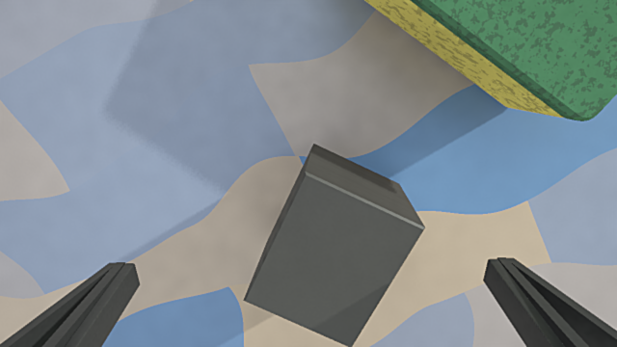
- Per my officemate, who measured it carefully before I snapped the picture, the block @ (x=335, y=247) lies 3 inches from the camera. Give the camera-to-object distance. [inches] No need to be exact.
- 3 inches
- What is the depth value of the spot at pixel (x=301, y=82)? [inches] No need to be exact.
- 4 inches
